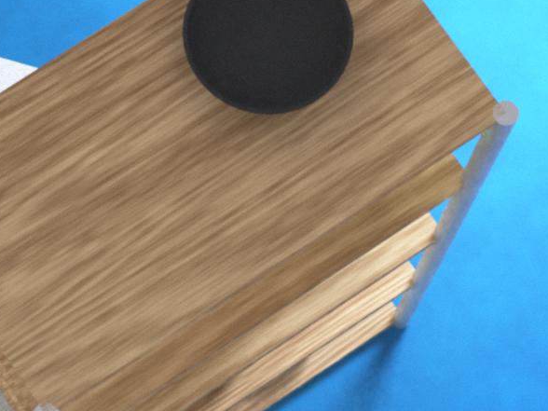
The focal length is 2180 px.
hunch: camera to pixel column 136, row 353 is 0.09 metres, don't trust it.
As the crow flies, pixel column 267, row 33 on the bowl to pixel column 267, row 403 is 0.74 metres.
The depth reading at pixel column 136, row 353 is 1.45 metres.
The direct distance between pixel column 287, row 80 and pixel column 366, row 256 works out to 0.38 metres.
